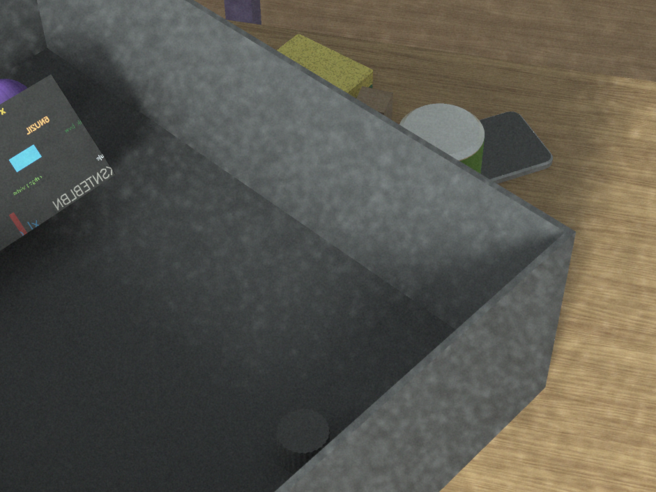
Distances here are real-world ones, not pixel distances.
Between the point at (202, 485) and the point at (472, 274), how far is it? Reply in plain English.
The vector from the point at (472, 274) to the point at (202, 485) has a length of 245 mm.
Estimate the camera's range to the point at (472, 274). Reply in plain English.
The camera is separated from the point at (472, 274) by 915 mm.
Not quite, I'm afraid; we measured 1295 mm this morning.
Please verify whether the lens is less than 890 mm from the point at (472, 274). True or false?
False.
